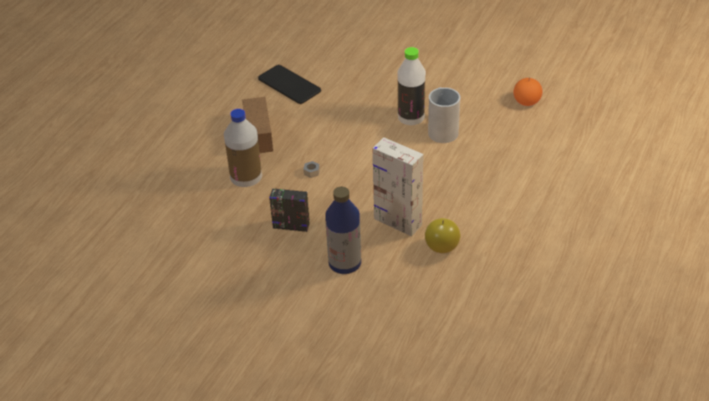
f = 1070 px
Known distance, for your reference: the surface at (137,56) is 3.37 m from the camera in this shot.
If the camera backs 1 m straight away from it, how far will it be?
That comes to 4.37 m.
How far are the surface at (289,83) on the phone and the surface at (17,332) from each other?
Straight line: 1.12 m.
